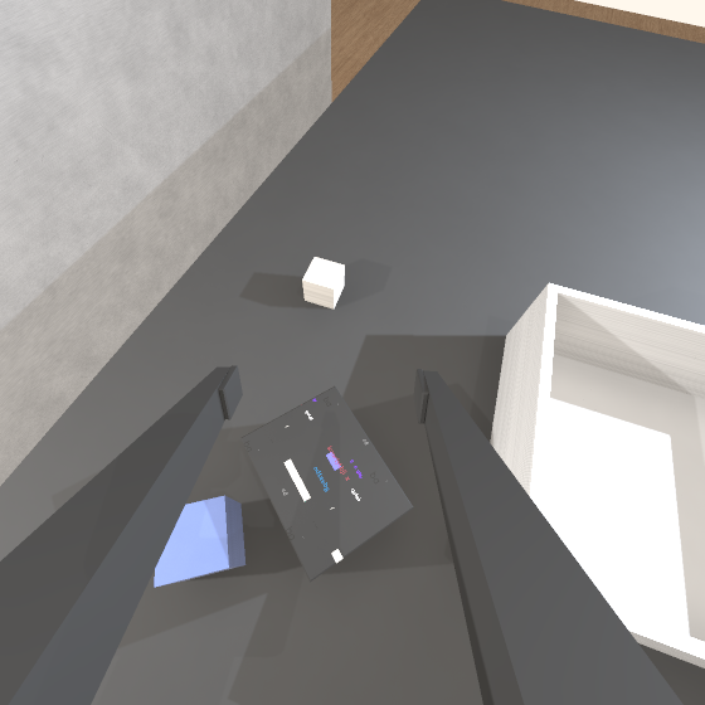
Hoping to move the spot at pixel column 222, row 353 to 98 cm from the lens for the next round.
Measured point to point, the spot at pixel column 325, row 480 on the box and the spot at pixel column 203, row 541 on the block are 8.7 cm apart.
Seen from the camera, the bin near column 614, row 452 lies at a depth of 31.8 cm.
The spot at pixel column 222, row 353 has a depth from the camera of 35.2 cm.
